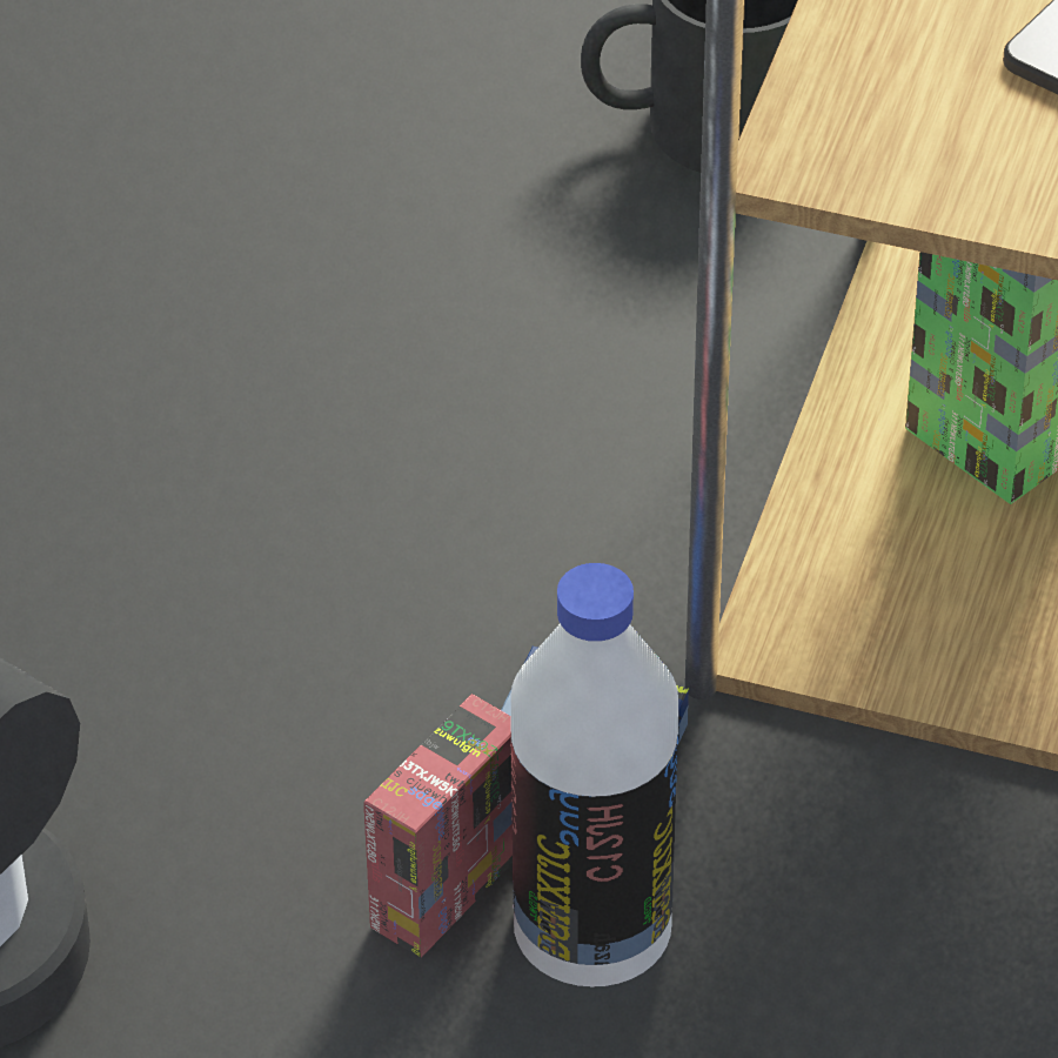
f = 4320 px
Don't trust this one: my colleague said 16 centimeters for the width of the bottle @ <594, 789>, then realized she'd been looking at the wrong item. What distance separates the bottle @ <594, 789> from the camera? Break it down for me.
True span ≈ 6.6 cm
Opposite edges: (511, 774), (675, 774)
Span in the image = 675 − 511 = 164 px
Depth = focal length × true span ÷ span in the image = 4320 × 6.6 ÷ 164 = 173.9 cm
